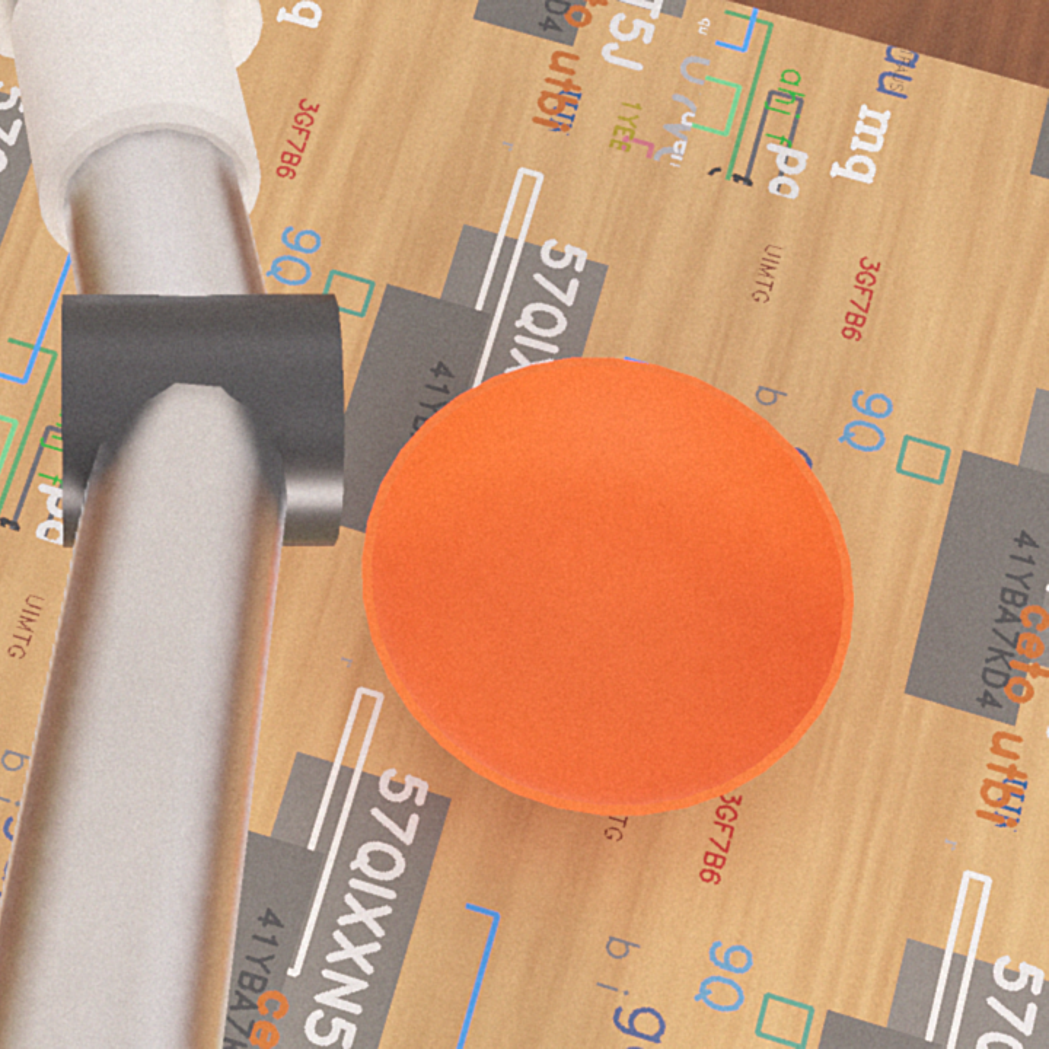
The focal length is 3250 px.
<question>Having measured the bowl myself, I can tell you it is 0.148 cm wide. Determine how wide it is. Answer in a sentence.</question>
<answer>I think there's been a mix-up: it looks like 0.148 m, not 0.148 cm.</answer>
